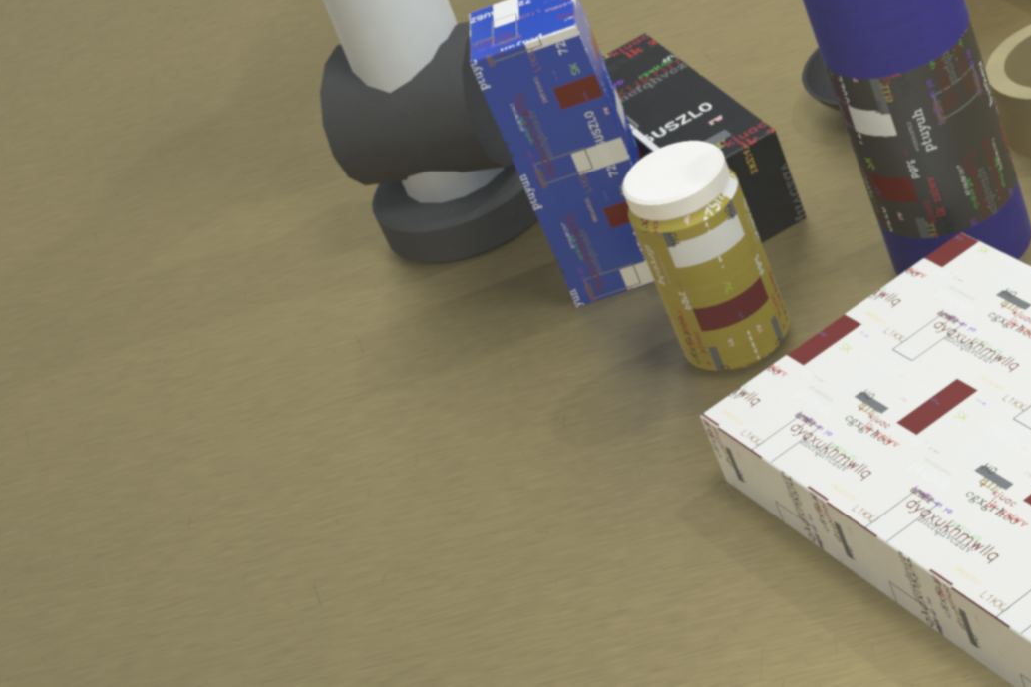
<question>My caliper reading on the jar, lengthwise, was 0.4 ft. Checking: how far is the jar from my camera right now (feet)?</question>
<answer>3.9</answer>
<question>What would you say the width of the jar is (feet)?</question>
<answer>0.2</answer>
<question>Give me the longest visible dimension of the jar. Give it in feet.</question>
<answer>0.4</answer>
